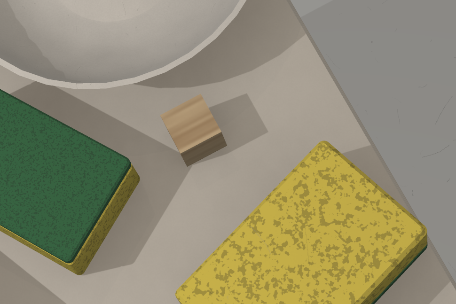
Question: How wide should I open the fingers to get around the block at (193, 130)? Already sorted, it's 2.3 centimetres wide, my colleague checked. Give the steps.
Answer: Real size ≈ 2.3 cm, as given
So the width is 2.3 cm.
